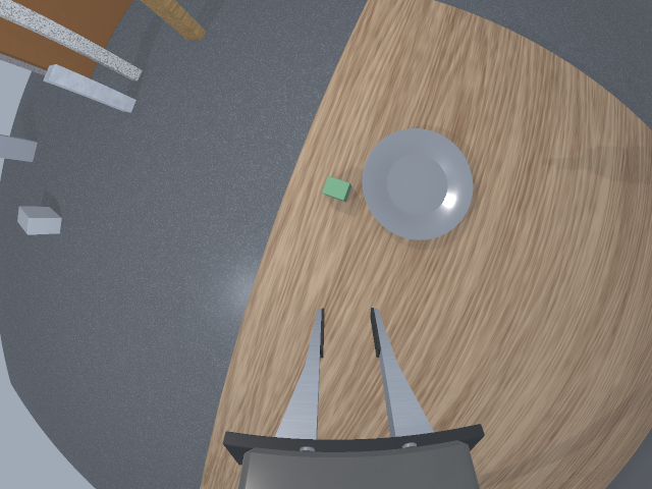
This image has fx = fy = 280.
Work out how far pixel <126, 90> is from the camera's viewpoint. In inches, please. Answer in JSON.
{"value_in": 51.7}
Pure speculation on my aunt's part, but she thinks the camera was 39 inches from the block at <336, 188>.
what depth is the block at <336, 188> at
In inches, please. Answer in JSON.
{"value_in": 14.7}
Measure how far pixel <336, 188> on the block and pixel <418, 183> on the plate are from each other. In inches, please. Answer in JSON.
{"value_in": 4.6}
